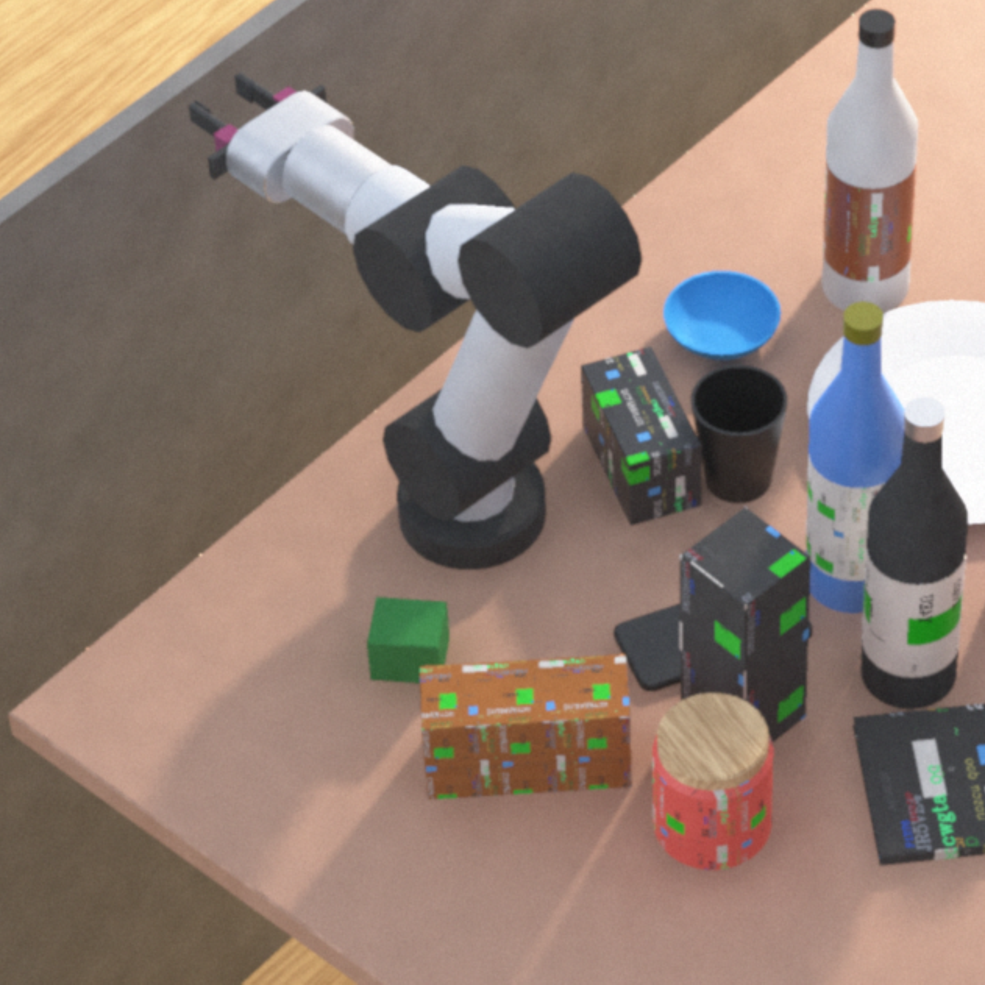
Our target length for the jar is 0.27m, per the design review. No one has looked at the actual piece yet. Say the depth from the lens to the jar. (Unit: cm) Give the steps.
Physical span ≈ 13.3 cm
Edges: (712, 693), (712, 868)
Span in pixels = 868 - 693 = 175 px
Focal length ≈ 3760 px
Depth = focal length · physical span / span in pixels = 3760 · 13.3 / 175 = 285.8 cm
